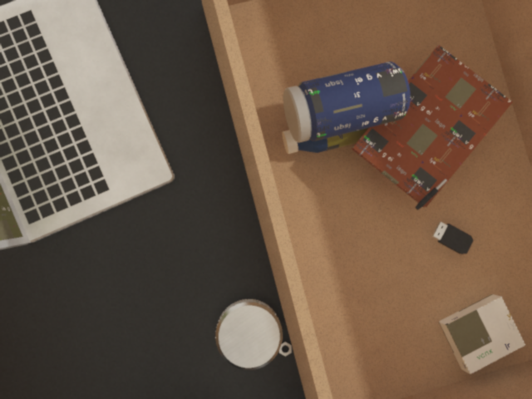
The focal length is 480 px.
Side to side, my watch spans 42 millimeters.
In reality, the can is 84 millimeters wide.
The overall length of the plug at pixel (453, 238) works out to 52 millimeters.
